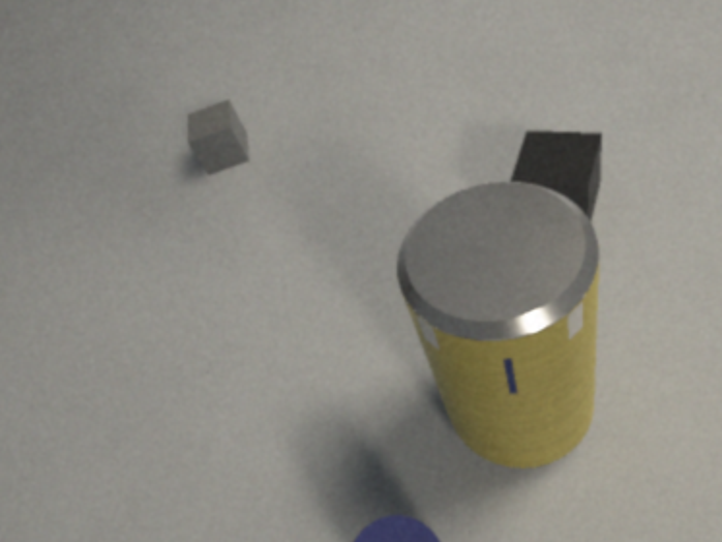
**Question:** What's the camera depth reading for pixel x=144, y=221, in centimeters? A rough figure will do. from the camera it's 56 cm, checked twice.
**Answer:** 56

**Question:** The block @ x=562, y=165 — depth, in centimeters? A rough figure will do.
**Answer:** 41

